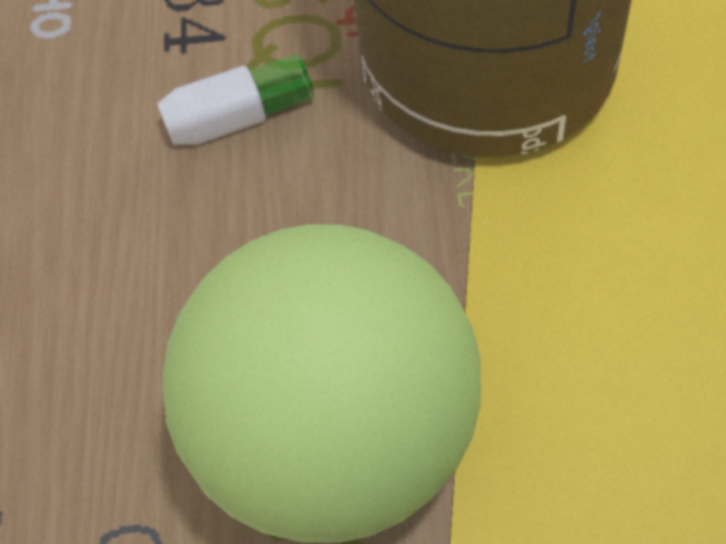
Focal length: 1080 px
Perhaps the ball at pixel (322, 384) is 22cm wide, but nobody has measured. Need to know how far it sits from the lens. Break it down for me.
Physical size ≈ 6.3 cm
Edges: (163, 383), (480, 383)
Apparent size = 480 − 163 = 317 px
Distance from the camera = focal length × physical size / apparent size = 1080 × 6.3 / 317 = 21.5 cm
